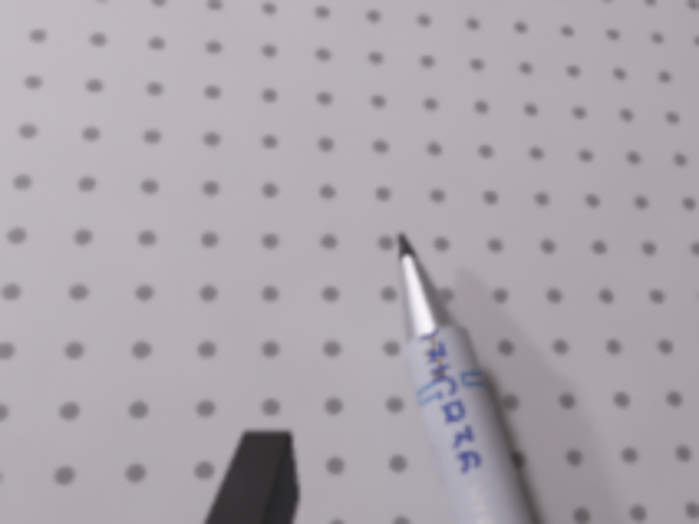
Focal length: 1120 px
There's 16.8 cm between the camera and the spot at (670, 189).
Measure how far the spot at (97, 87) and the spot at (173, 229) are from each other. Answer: 2.5 cm.
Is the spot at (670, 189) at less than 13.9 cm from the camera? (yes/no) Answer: No.
